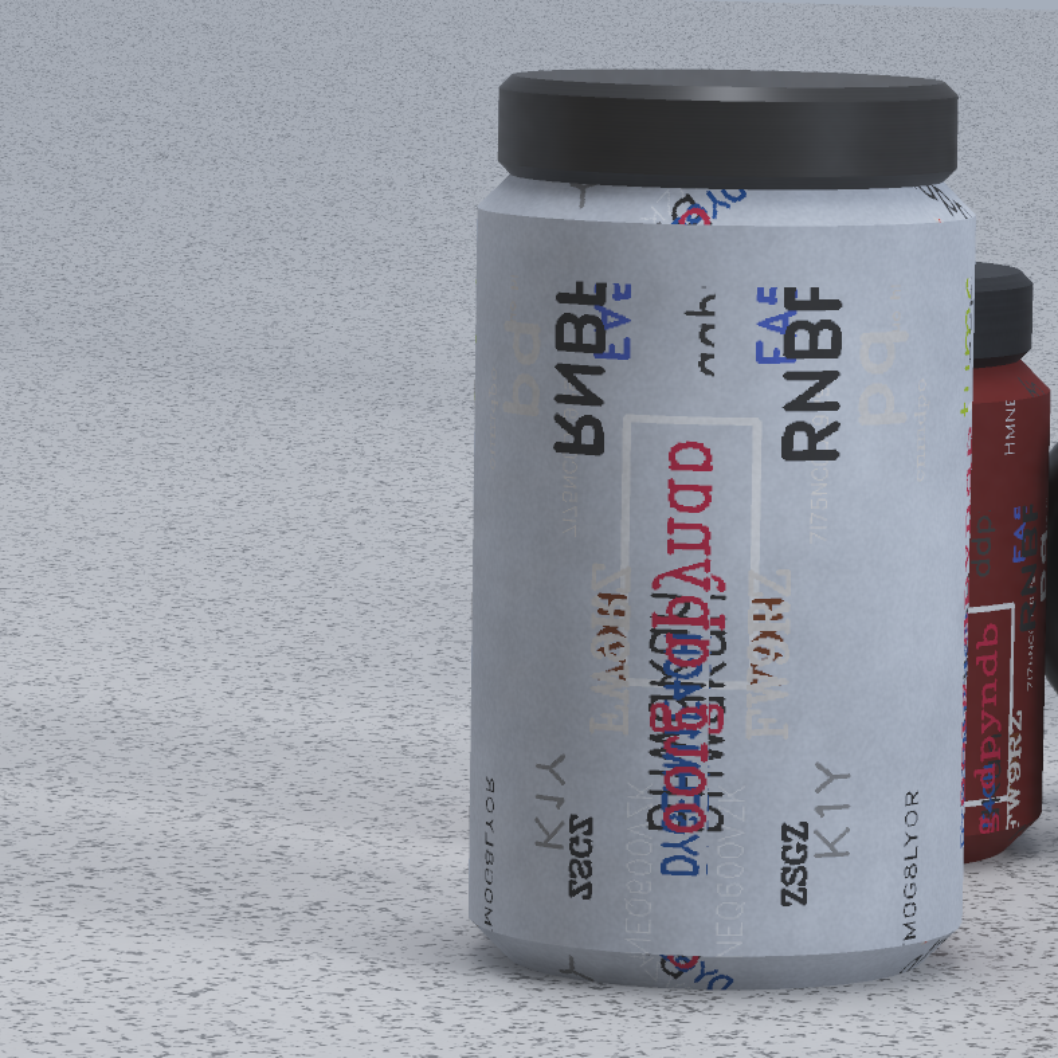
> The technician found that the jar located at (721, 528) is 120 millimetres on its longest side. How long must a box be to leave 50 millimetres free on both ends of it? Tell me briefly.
That comes to 220 millimetres.
